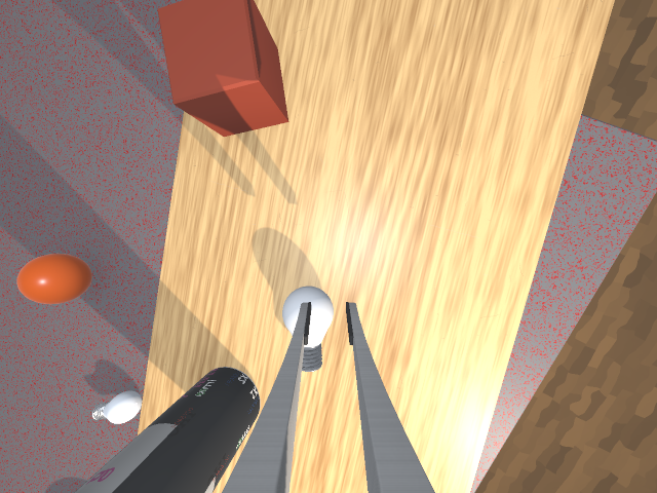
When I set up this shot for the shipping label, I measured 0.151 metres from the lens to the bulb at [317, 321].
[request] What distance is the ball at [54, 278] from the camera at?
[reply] The depth is 0.181 metres.
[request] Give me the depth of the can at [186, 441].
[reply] The depth is 0.13 metres.
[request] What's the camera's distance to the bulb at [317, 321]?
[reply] It's 0.151 metres.
